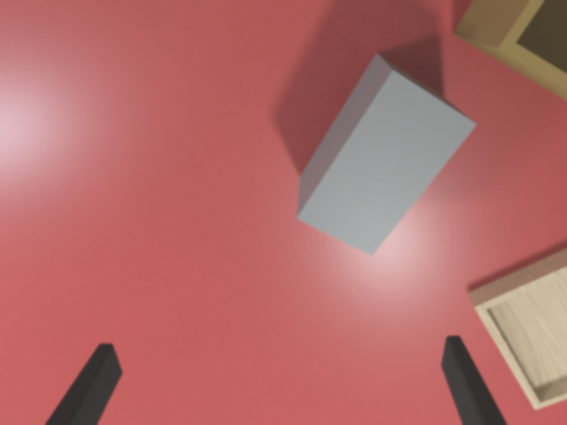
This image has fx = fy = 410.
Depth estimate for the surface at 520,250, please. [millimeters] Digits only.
287
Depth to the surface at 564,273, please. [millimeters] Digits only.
275
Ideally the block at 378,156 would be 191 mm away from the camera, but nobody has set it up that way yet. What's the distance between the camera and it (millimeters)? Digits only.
202
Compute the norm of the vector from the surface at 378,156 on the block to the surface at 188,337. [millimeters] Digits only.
233
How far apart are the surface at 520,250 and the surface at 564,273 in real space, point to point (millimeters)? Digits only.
32
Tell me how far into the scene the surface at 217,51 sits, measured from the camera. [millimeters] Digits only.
237
